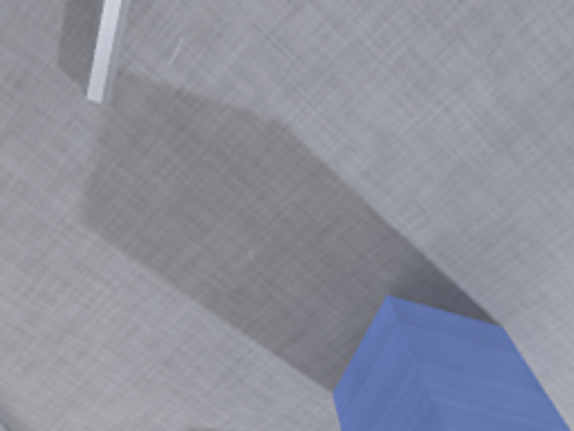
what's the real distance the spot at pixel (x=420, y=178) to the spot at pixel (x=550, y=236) approximately 4 cm
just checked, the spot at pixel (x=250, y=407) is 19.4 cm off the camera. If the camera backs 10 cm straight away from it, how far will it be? 29.4 cm
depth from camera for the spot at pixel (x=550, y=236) approximately 17.8 cm
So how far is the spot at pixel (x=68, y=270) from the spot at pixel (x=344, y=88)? approximately 8.3 cm
